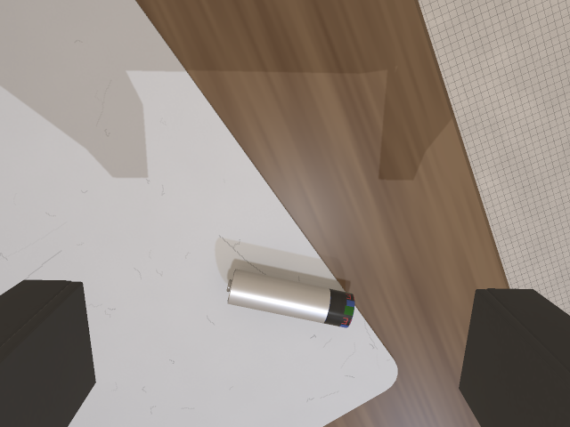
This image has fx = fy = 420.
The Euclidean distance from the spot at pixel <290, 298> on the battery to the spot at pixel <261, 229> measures 1.2 inches.
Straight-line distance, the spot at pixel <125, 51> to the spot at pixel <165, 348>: 4.9 inches.
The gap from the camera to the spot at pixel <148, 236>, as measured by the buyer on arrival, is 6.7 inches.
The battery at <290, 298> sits 6.4 inches from the camera.
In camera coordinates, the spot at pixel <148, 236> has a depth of 6.7 inches.
